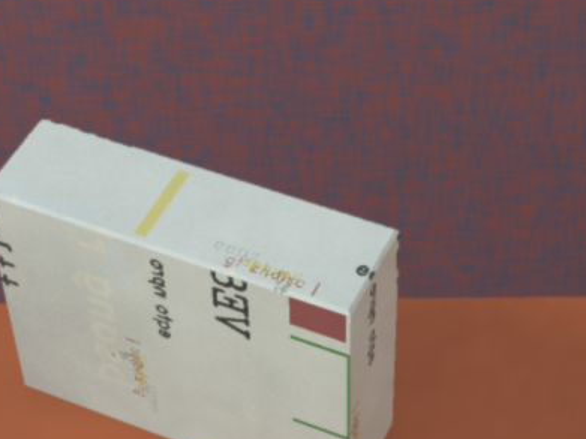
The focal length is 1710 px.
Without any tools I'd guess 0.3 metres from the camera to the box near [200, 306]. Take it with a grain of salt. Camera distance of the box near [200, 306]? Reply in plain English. Depth: 0.359 metres.
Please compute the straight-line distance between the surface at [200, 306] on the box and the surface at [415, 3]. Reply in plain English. Around 0.353 metres, point to point.
